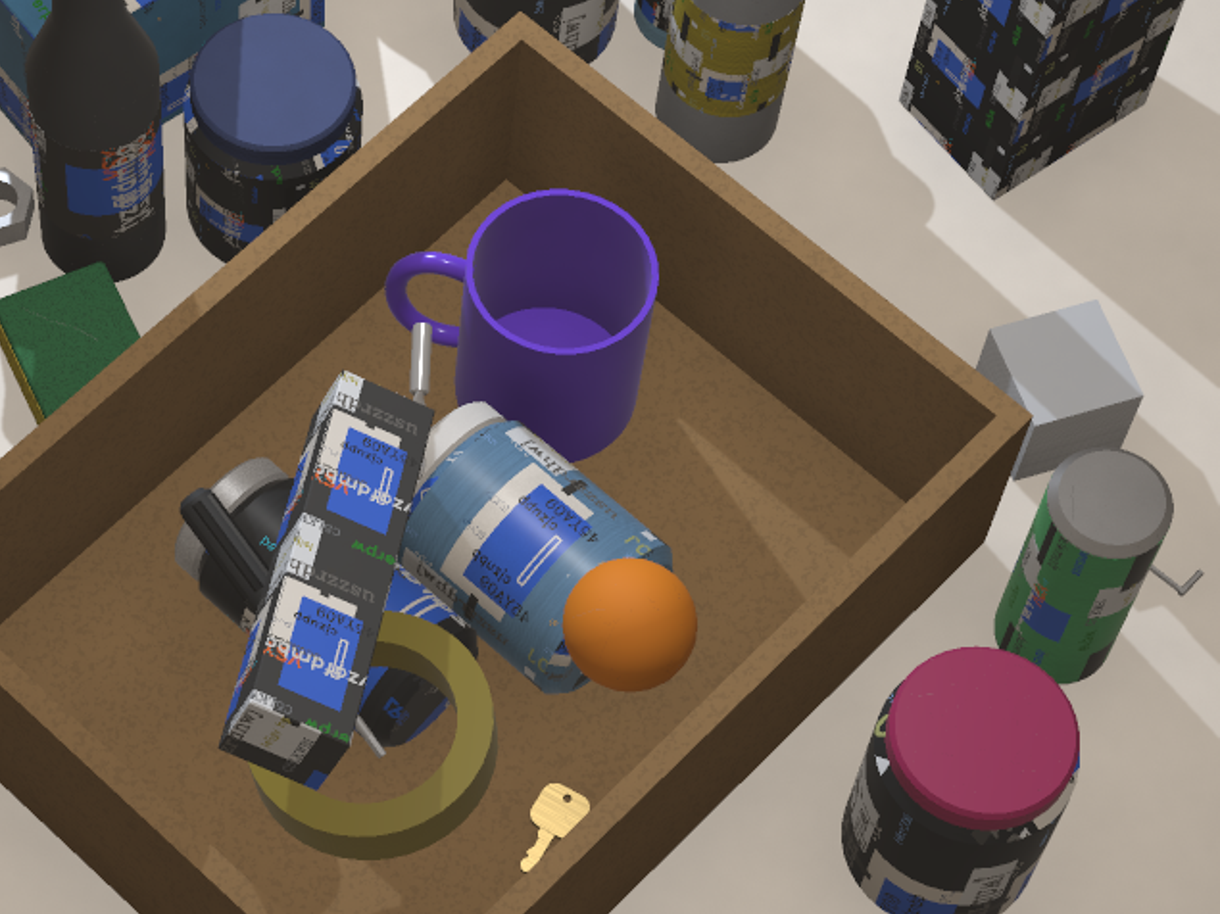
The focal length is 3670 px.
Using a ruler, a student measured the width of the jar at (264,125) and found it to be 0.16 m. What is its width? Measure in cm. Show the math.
Physical span ≈ 16.0 cm, as given
There's nothing to calculate: the width is 16.0 cm.
